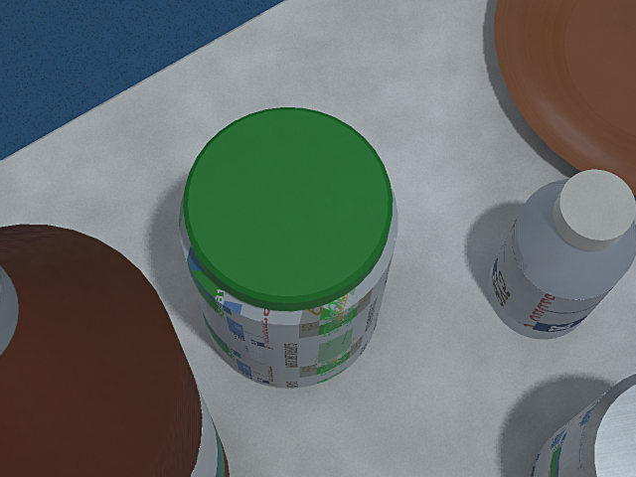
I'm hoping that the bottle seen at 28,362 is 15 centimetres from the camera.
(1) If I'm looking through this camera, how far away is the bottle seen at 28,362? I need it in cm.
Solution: Approx. 25.7 centimetres.
